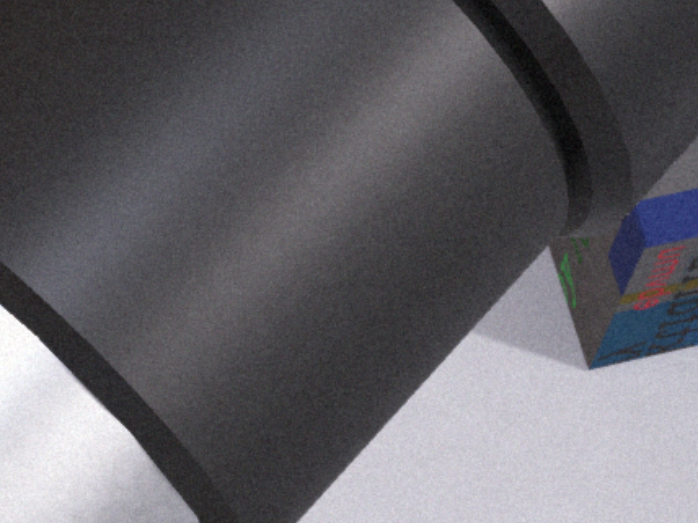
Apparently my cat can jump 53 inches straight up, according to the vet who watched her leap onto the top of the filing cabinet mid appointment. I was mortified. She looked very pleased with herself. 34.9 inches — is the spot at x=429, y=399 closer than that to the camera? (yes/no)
yes
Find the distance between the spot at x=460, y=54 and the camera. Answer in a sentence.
It's 12.9 inches away.
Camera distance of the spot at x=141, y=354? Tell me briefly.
12.3 inches or so.
